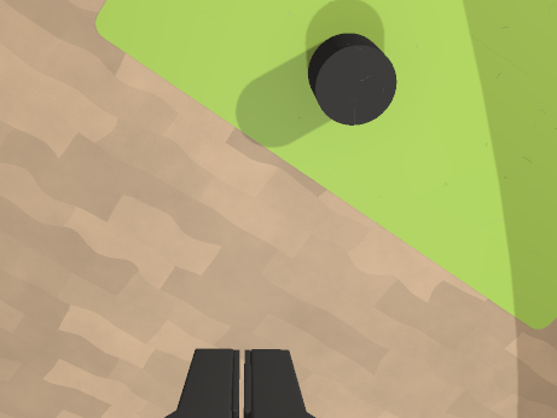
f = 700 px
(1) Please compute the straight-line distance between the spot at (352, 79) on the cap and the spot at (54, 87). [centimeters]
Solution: From the spot at (352, 79) on the cap to the spot at (54, 87) it is 17 centimeters.
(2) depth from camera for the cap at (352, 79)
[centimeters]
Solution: The cap at (352, 79) sits 39 centimeters from the camera.
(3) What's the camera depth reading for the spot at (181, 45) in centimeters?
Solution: Along the camera's viewing axis, the spot at (181, 45) is 40 centimeters out.
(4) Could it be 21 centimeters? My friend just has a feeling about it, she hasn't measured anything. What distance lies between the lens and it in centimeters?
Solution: Seen from the camera, the spot at (181, 45) lies at a depth of 40 centimeters.
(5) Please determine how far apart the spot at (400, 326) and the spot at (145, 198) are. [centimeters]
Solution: Taking depth into account, the spot at (400, 326) and the spot at (145, 198) are 20 centimeters apart.
